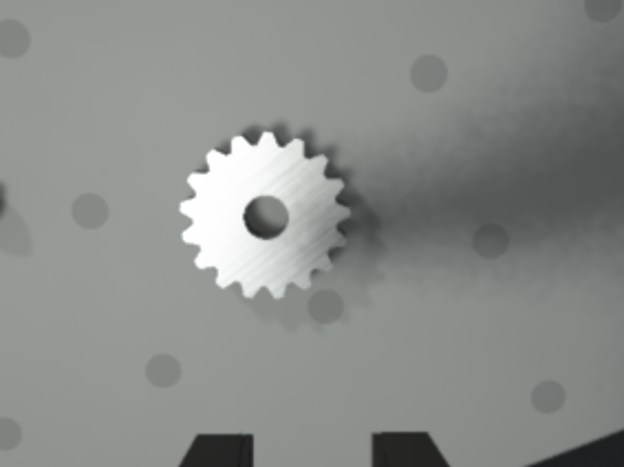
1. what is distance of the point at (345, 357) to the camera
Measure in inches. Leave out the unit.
10.5
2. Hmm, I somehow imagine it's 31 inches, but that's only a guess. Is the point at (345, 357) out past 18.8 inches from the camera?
nope
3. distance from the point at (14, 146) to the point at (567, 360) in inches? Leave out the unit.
7.8
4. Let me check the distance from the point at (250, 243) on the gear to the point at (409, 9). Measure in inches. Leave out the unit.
3.5
